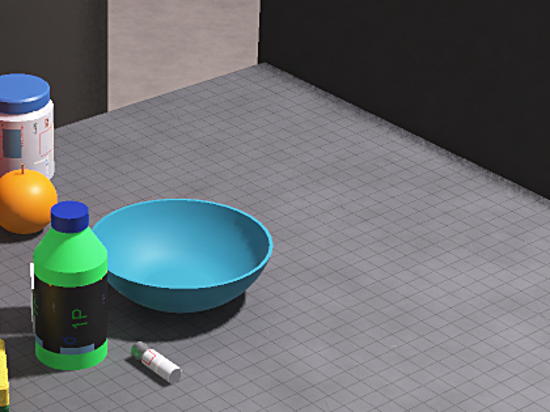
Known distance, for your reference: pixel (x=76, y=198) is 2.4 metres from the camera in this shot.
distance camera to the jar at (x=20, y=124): 2.36 metres.
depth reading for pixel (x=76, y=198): 2.4 metres.
